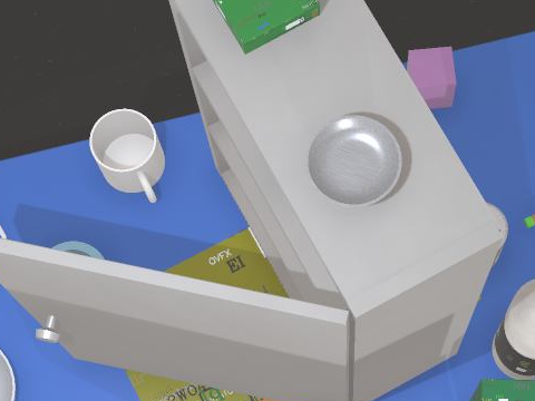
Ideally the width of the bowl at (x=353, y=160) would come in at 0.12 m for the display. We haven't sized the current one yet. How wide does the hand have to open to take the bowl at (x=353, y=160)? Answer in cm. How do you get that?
Depth ≈ 138.3 cm
Opposite edges: (305, 160), (401, 160)
Size in the image = 401 − 305 = 96 px
Focal length ≈ 1440 px
Physical size = depth × size in the image ÷ focal length = 138.3 × 96 ÷ 1440 = 9.2 cm
